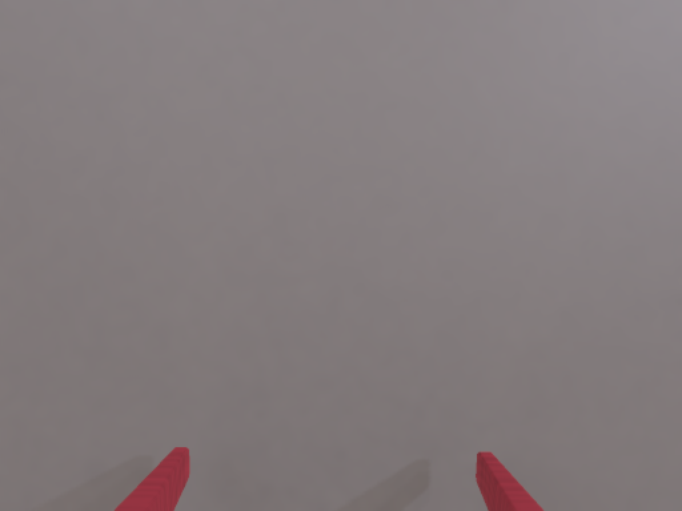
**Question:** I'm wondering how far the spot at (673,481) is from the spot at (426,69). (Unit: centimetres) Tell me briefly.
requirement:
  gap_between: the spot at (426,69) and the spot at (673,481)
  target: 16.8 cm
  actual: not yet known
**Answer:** Measured point to point, the spot at (426,69) and the spot at (673,481) are 13 cm apart.

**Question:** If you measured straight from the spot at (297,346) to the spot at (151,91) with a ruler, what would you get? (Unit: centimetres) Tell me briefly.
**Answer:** Between the spot at (297,346) and the spot at (151,91), the distance is 7.6 cm.

